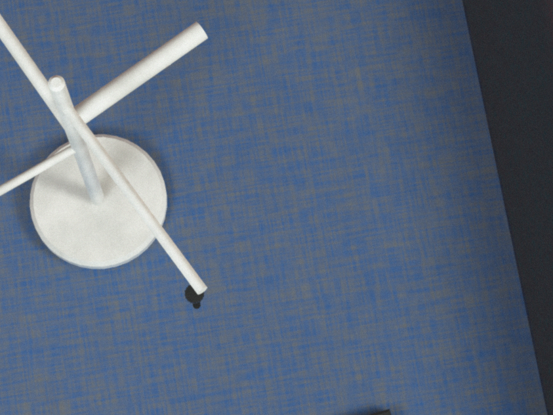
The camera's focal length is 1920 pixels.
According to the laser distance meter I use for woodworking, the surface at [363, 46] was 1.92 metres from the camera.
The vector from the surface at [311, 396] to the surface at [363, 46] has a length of 0.36 metres.
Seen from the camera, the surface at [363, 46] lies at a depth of 1.92 metres.
